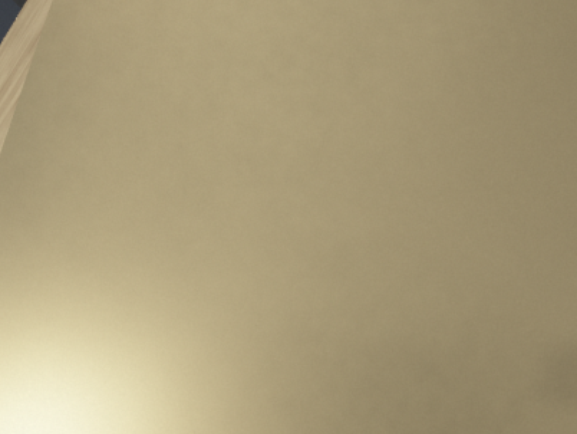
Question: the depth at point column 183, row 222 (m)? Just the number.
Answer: 0.28

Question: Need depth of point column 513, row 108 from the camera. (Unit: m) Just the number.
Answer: 0.272

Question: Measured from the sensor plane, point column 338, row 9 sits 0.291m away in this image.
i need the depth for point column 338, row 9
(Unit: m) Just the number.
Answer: 0.291

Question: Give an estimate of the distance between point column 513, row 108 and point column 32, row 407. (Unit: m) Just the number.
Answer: 0.232

